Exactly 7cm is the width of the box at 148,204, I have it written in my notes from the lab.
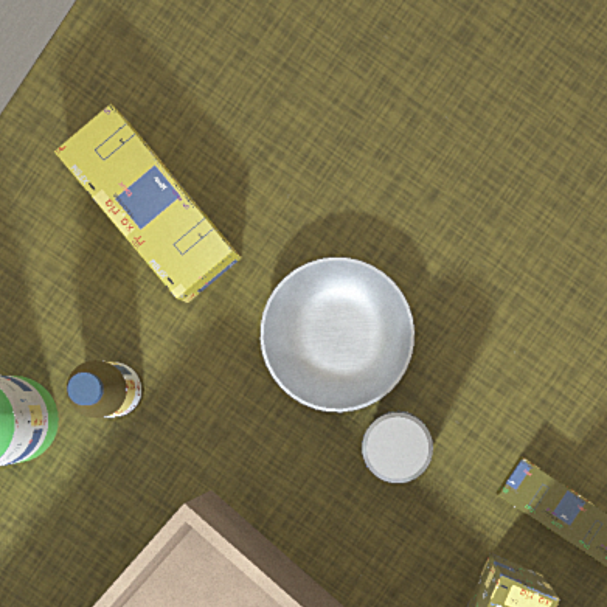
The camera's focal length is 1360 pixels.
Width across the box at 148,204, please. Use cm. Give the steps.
True span ≈ 7.0 cm (your figure)
So the width is 7.0 cm.
